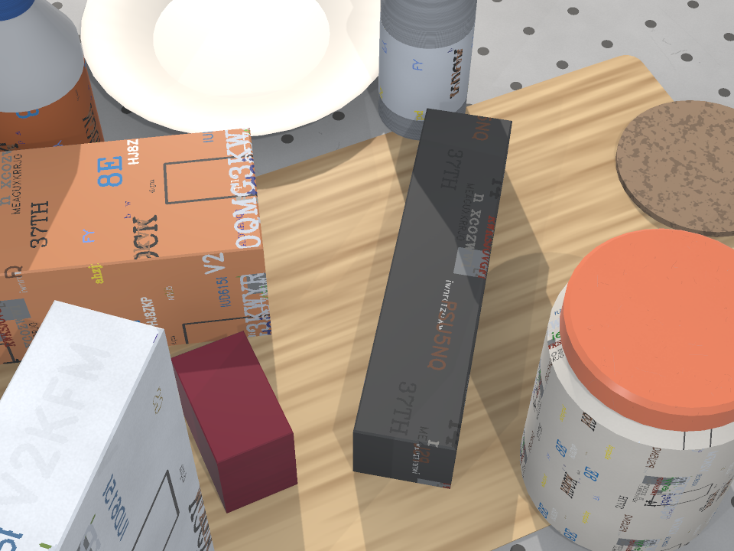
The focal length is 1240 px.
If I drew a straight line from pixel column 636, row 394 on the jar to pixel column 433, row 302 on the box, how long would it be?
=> About 5.5 inches, straight-line.
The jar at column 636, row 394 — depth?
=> Around 16.6 inches.
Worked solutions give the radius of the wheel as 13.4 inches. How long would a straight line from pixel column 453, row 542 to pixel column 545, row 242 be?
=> approx 6.5 inches
